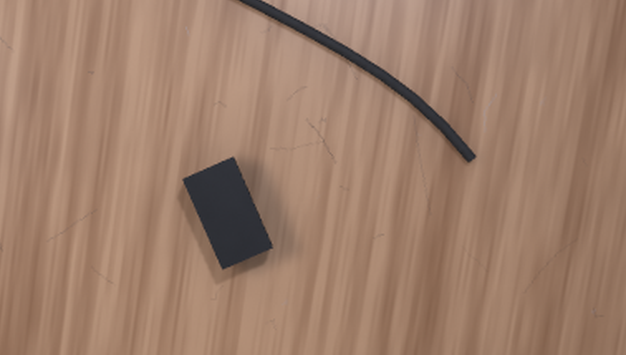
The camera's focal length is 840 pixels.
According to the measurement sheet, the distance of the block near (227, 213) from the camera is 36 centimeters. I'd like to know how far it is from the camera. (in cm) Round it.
36 centimeters
